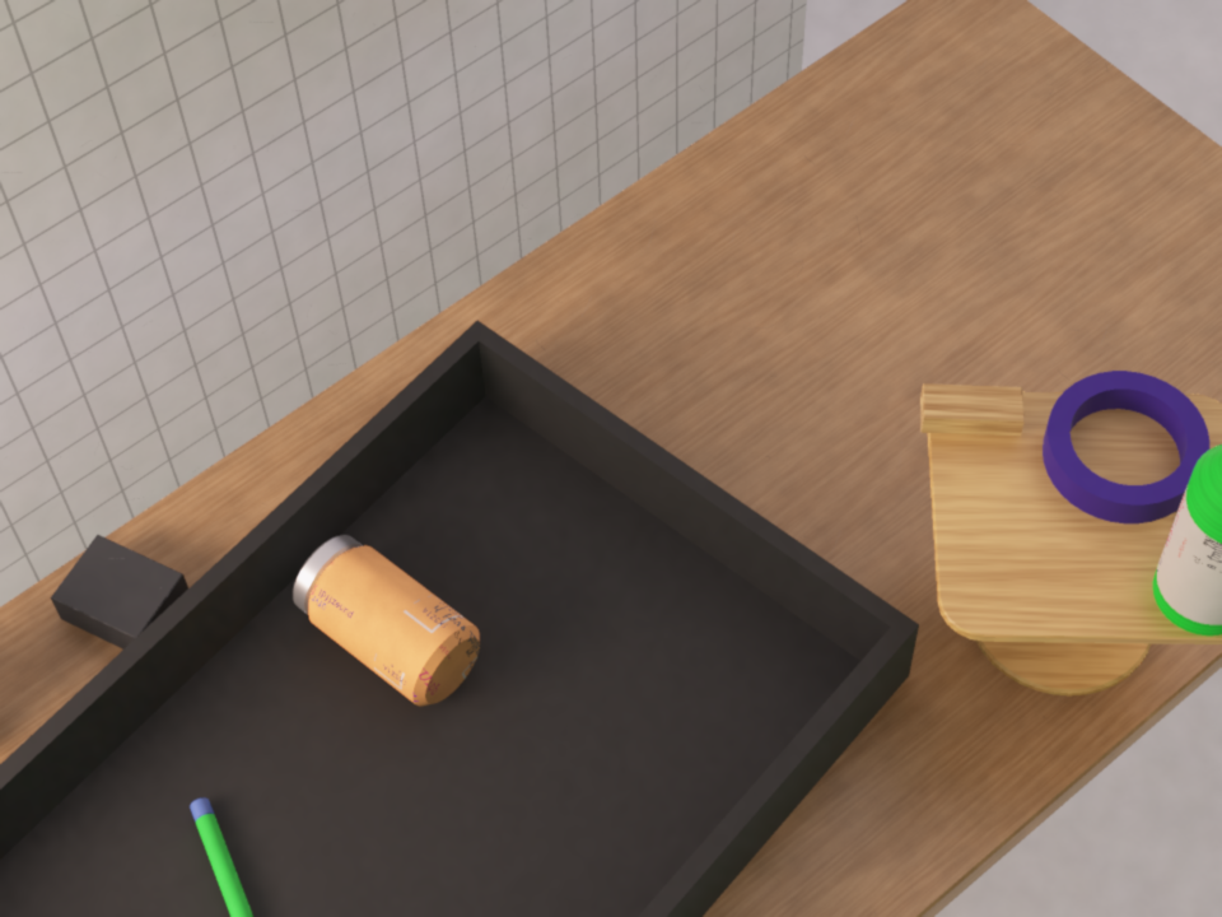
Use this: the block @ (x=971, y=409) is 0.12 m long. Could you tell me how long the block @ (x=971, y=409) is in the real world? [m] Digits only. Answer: 0.12
